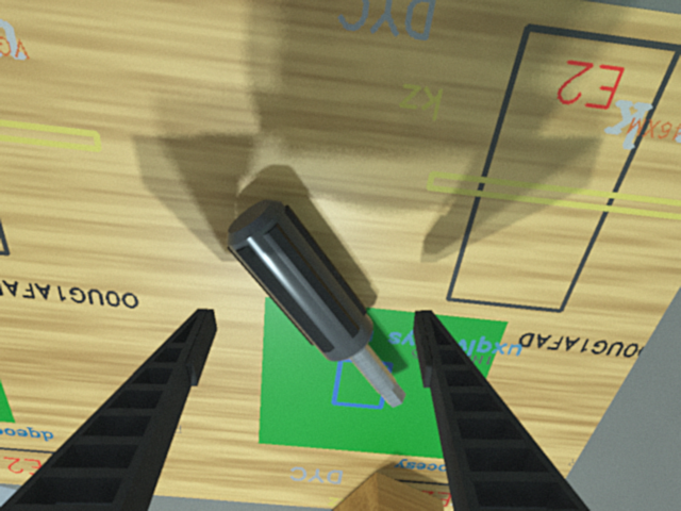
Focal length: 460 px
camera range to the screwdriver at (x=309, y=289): 16.3cm
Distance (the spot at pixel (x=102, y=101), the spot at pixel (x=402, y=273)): 12.4cm
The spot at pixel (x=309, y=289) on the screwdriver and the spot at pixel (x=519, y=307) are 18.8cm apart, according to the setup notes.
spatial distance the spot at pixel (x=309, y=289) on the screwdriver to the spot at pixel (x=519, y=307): 18.8cm
